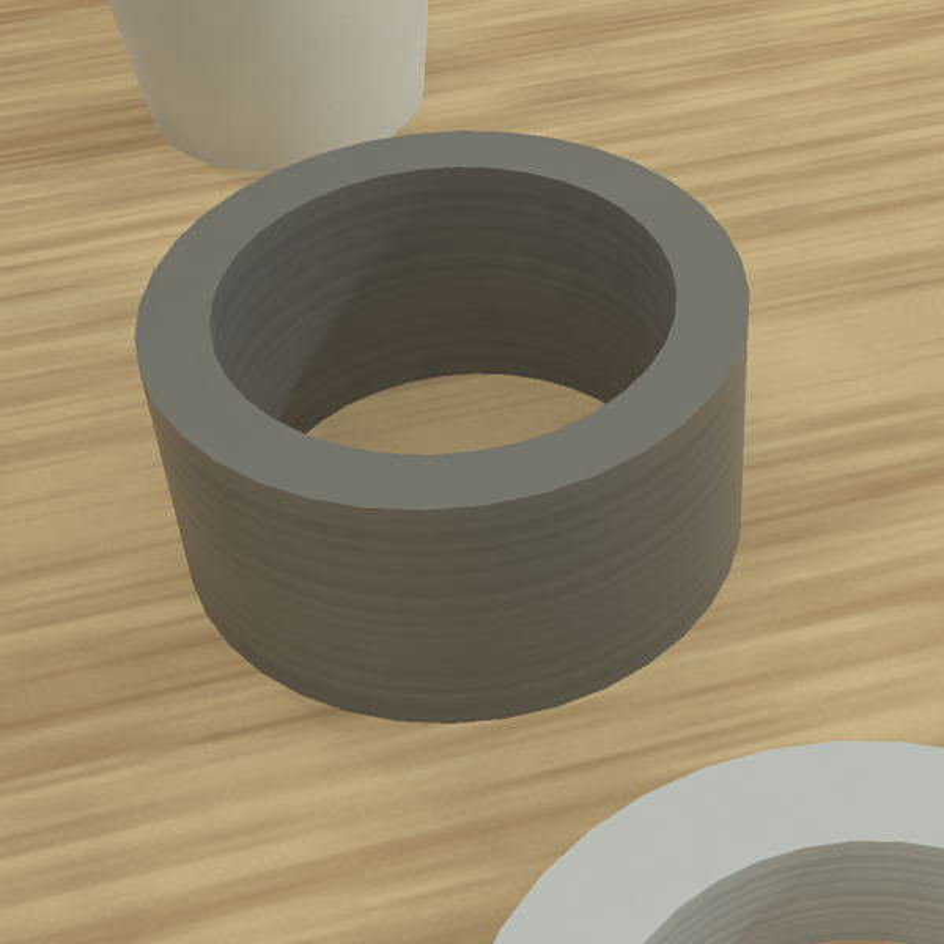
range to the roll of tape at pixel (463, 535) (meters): 0.273
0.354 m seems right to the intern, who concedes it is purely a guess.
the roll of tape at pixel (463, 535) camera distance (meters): 0.273
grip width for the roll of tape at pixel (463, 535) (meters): 0.093
